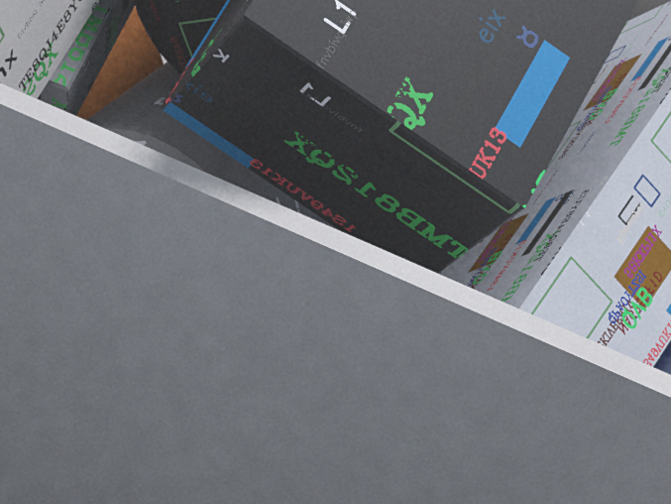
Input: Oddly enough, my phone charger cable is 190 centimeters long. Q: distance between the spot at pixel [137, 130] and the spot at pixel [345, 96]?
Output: ~11.9 centimeters
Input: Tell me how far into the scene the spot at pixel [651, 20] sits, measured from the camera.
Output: ~89.2 centimeters
